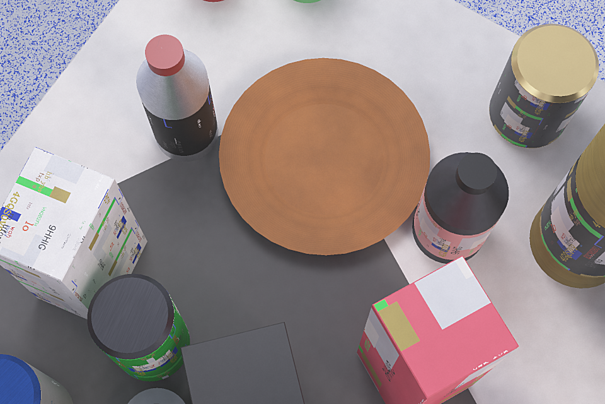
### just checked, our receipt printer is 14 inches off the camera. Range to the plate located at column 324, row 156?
Around 35.5 inches

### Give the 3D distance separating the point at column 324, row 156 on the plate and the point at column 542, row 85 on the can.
Around 8.2 inches

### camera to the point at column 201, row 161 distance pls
Around 35.6 inches

